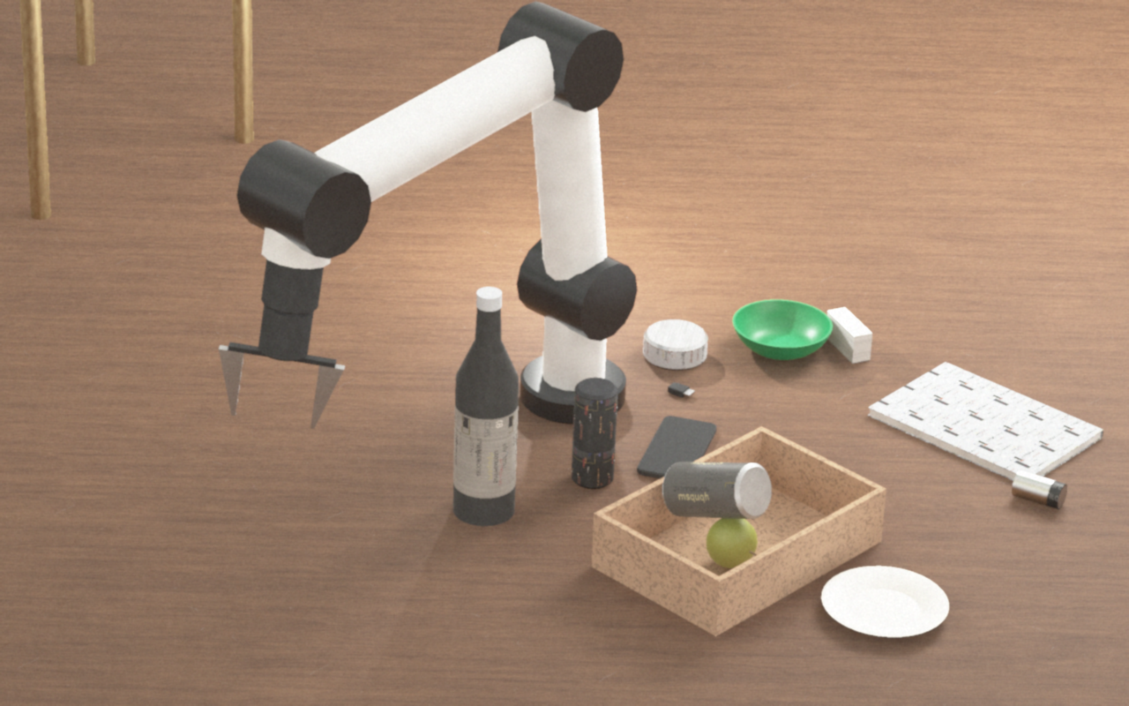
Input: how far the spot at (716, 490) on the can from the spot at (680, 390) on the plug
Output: 0.43 m.
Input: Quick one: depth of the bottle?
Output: 3.84 m.
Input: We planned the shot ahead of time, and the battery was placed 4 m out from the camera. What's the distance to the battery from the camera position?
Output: 4 m.
